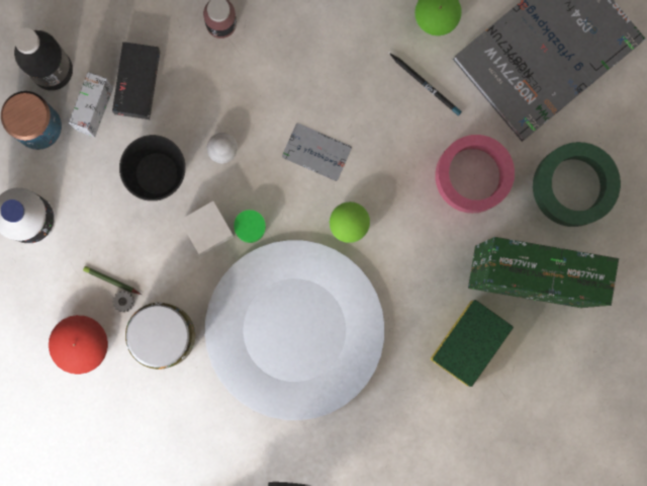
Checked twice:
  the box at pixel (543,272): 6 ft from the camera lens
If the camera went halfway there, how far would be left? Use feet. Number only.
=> 3
